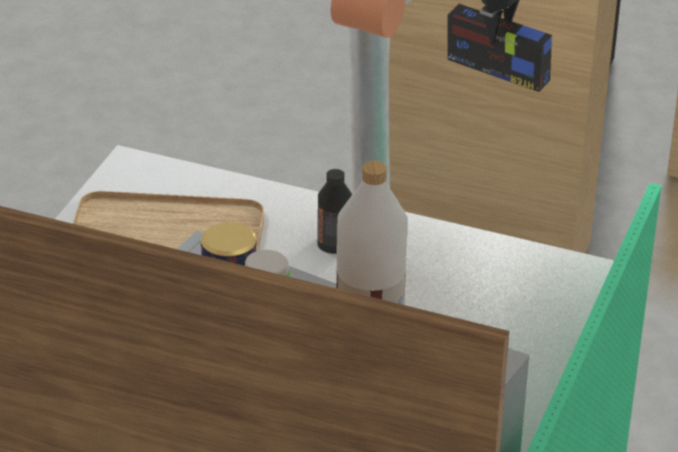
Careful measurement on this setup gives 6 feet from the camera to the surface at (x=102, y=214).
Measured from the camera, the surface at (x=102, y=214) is 6 feet away.
